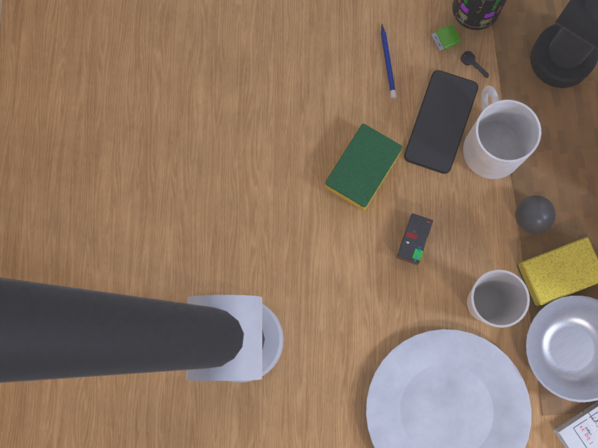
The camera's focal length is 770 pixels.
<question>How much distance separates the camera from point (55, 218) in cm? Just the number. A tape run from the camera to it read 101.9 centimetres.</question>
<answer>101.9</answer>
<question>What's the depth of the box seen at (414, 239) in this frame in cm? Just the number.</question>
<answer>97</answer>
